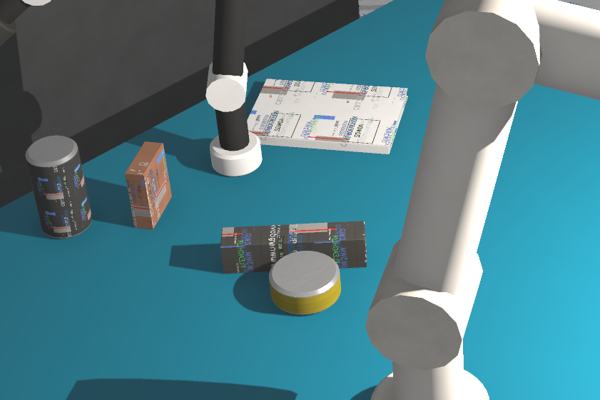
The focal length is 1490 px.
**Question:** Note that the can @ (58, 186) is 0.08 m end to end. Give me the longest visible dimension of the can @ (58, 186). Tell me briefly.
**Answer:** It's 0.08 m long.

